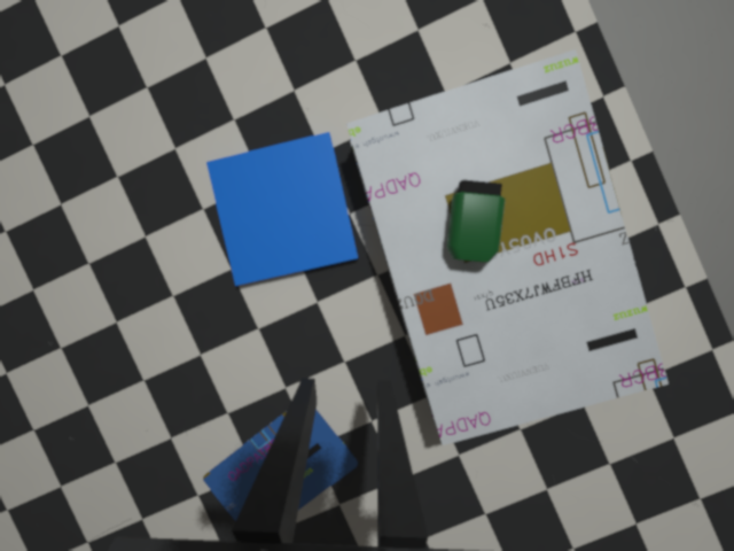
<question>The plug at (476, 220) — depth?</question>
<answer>Roughly 15 centimetres</answer>
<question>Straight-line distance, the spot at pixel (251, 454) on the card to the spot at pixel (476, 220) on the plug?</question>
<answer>Roughly 19 centimetres</answer>
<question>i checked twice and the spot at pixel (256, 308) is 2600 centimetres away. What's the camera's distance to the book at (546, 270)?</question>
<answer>Roughly 16 centimetres</answer>
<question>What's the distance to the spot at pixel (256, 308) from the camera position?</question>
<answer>Roughly 19 centimetres. The 2600 centimetres figure must have the wrong number or unit.</answer>
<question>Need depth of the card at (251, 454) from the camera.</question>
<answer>Roughly 19 centimetres</answer>
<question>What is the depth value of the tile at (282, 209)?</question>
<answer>Roughly 18 centimetres</answer>
